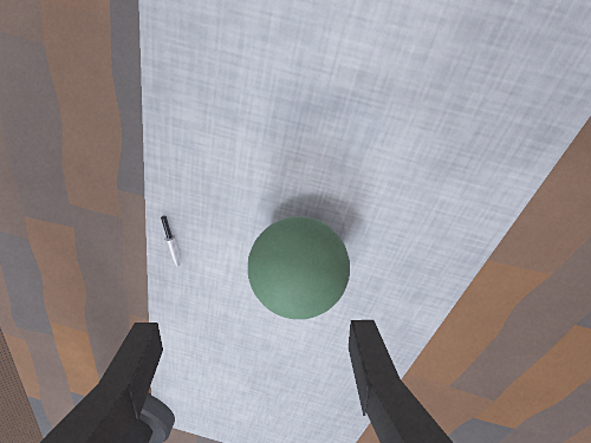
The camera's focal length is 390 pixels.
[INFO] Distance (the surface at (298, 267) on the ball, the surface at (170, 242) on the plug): 0.113 m
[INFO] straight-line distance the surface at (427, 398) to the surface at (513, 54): 0.28 m
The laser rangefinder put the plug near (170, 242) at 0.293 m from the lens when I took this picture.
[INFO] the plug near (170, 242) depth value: 0.293 m
